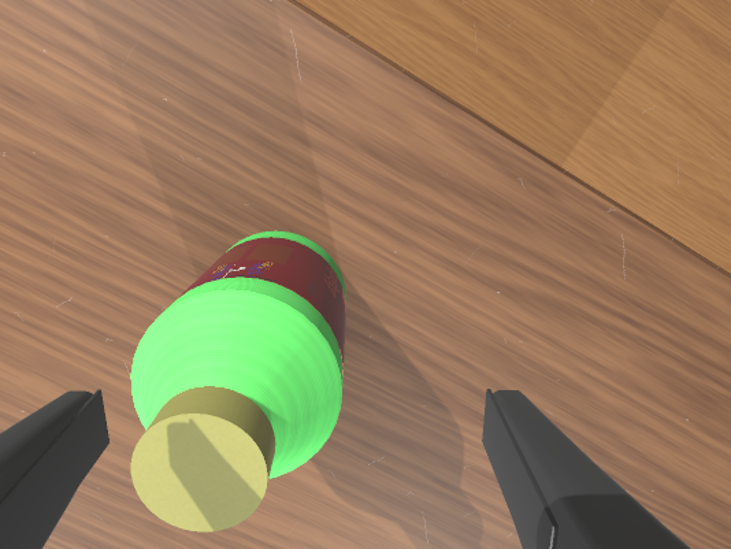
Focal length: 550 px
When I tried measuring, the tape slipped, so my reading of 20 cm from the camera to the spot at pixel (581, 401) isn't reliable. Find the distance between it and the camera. 26.3 cm
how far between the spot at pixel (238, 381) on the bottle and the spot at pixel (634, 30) 86.4 cm
